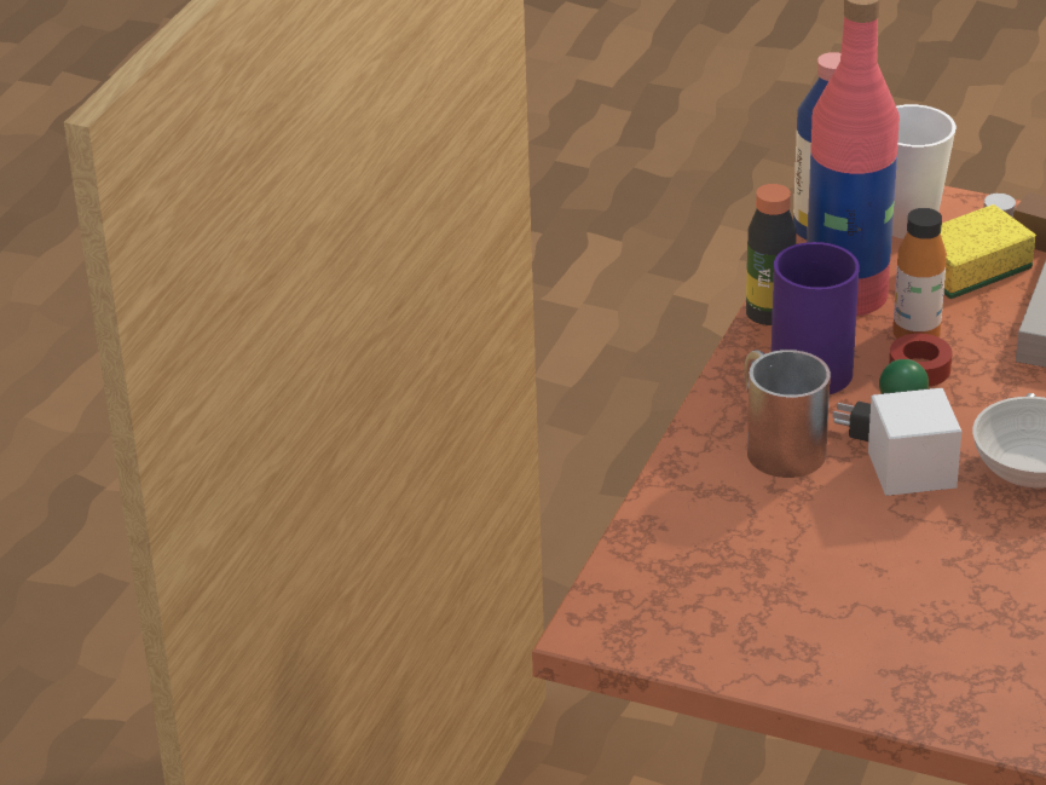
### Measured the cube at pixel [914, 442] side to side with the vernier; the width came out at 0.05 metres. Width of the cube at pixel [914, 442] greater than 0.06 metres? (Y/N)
N

